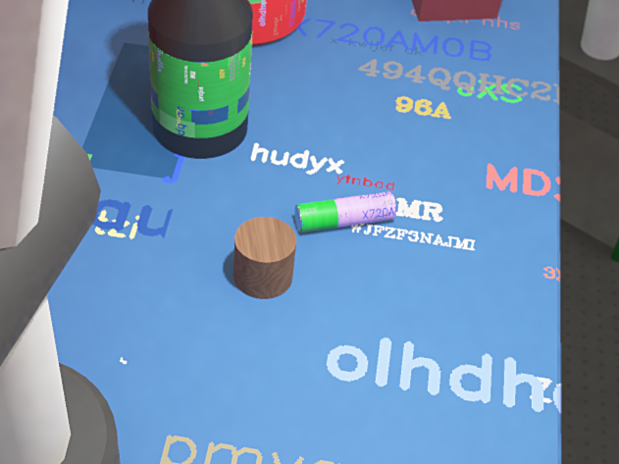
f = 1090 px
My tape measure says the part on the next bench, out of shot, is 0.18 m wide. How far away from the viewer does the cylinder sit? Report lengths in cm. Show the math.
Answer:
Physical span ≈ 2.8 cm
Endpoints: (233, 256), (293, 259)
Span in the image = sqrt((293 - 233)^2 + (259 - 256)^2) = 60 px
Depth = focal length * physical span / span in the image = 1090 * 2.8 / 60 = 50.9 cm
